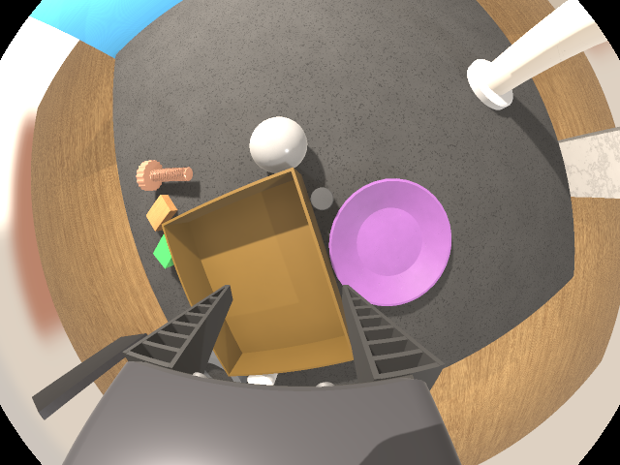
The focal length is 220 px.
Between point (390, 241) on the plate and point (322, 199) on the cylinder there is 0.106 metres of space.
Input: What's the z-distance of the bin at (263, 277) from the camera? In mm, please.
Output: The camera is 292 mm from the bin at (263, 277).
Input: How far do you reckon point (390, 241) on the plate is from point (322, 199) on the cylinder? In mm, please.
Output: 106 mm
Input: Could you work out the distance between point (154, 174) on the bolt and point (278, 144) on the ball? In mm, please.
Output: I get 205 mm.
